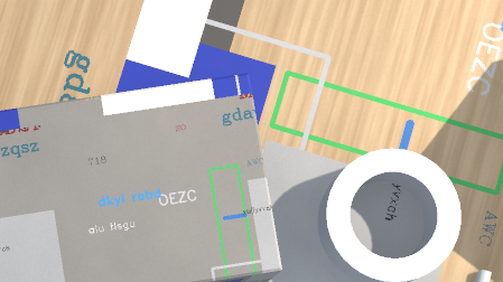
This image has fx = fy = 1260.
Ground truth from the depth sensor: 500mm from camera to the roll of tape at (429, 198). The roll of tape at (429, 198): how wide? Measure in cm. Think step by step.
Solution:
Distance from the camera = 50.0 cm, as given
Endpoints: (339, 269), (440, 169)
Apparent size = √((440 - 339)² + (269 - 169)²) = 142 px
Real size = distance from the camera × apparent size / focal length = 50.0 × 142 / 1260 = 5.6 cm
